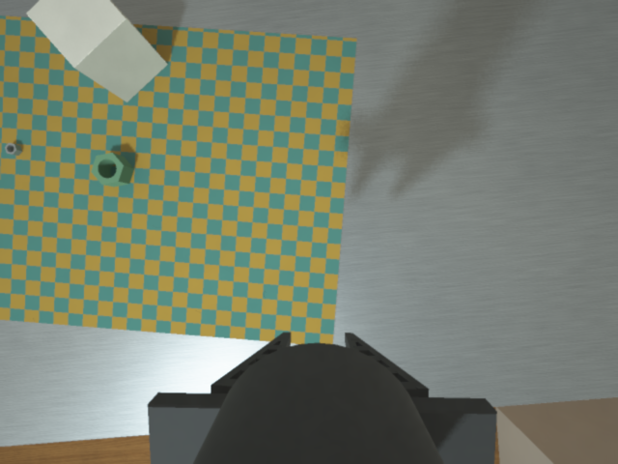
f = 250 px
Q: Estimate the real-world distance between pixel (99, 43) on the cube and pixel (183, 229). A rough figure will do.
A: 15 cm
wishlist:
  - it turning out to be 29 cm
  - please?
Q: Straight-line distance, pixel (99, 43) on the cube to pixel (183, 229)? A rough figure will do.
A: 15 cm
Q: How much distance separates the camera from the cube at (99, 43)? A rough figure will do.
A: 18 cm
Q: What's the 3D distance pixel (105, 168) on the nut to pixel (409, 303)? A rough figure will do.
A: 30 cm
